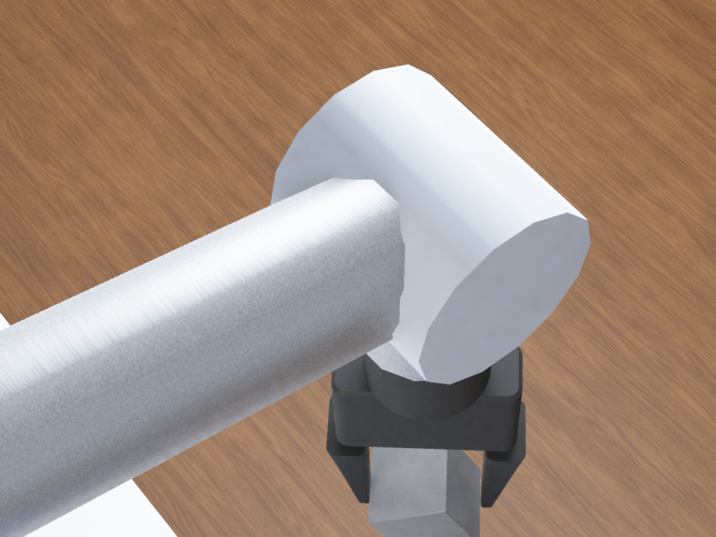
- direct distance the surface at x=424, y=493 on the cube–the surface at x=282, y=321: 28.8 centimetres.
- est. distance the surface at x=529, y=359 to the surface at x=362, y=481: 130.9 centimetres.
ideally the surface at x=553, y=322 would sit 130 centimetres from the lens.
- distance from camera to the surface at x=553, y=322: 215.3 centimetres.
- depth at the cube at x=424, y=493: 83.6 centimetres.
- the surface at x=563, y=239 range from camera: 61.9 centimetres.
